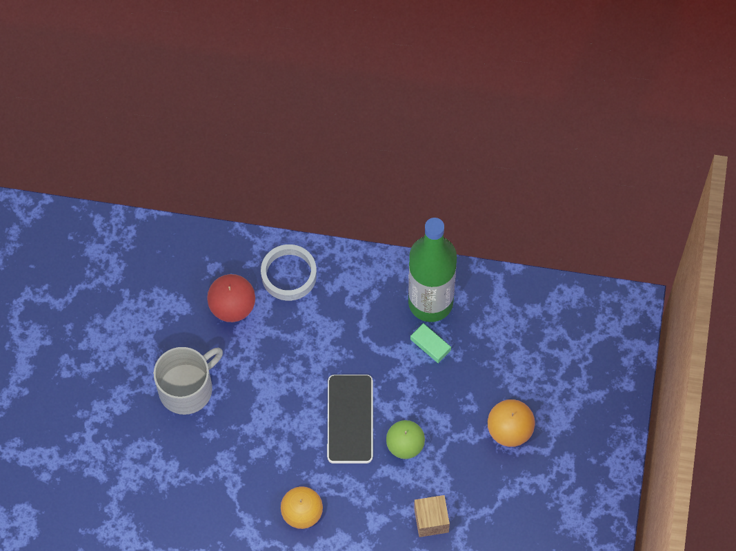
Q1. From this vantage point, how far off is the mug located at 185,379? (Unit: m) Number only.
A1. 3.48

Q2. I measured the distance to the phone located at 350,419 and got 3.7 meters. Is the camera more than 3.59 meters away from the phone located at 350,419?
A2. Yes

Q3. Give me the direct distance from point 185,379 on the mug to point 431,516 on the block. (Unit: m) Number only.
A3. 0.51

